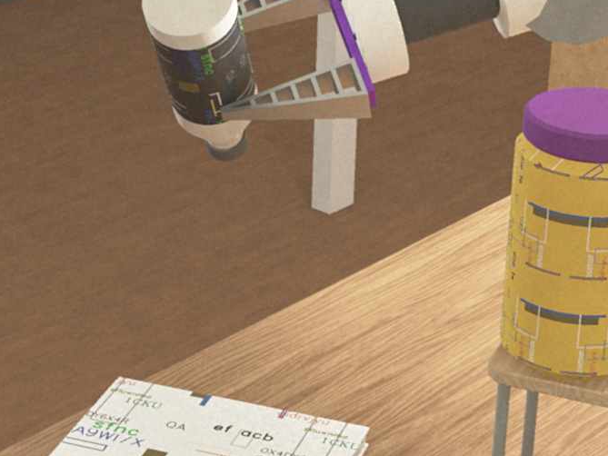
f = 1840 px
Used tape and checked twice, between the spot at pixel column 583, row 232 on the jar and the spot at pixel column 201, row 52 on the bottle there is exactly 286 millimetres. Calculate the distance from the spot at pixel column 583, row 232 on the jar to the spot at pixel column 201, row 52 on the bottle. 286 millimetres.
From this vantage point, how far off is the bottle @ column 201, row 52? Around 914 millimetres.
